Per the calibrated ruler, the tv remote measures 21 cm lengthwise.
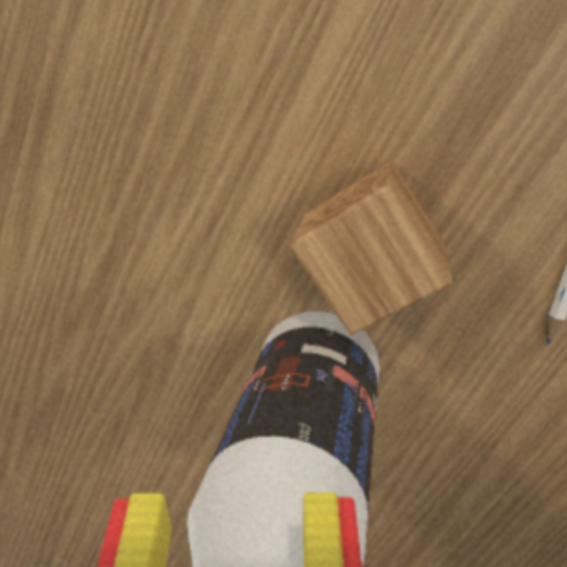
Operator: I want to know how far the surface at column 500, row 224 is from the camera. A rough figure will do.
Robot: 23 cm
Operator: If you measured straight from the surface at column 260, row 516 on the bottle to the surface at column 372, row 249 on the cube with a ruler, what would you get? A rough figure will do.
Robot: 9 cm
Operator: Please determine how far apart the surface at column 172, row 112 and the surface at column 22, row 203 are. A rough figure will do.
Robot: 9 cm
